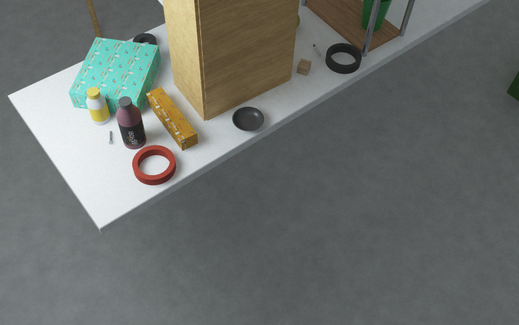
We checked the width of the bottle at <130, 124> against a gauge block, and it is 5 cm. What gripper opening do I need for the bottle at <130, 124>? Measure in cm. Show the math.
Physical size = 5.0 cm (your figure)
No estimate is needed, so the answer is 5.0 cm.
